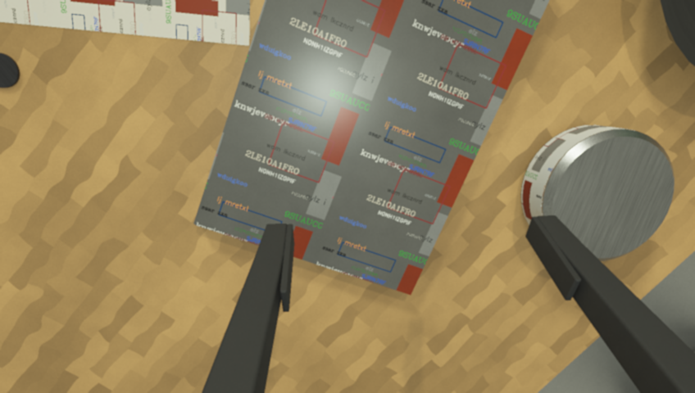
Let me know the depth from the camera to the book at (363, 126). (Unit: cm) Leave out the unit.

24.1

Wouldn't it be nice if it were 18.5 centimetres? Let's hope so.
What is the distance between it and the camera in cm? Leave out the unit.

24.1

